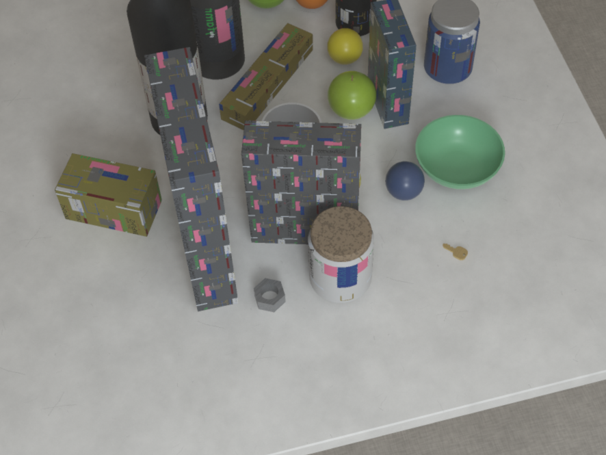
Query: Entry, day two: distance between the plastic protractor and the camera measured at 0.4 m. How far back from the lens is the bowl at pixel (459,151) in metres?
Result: 1.6 m.
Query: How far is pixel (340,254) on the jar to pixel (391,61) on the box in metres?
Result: 0.3 m.
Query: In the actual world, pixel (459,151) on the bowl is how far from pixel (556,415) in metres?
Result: 1 m.
